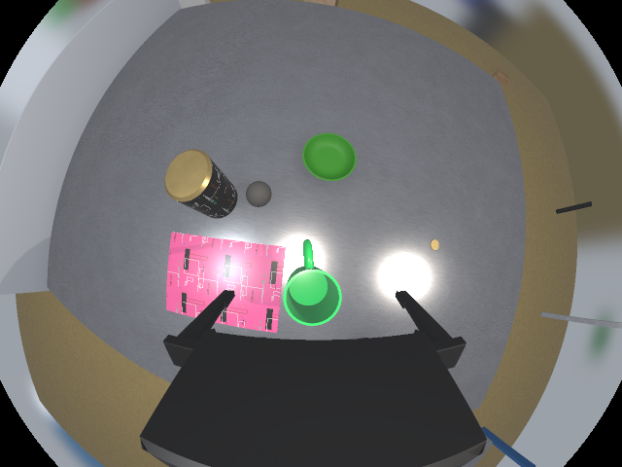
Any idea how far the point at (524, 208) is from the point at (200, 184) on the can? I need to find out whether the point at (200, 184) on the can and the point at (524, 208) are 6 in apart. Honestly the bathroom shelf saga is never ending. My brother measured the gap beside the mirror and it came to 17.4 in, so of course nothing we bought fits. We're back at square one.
Close to 29 in.
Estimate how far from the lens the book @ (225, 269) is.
Close to 12.1 in.
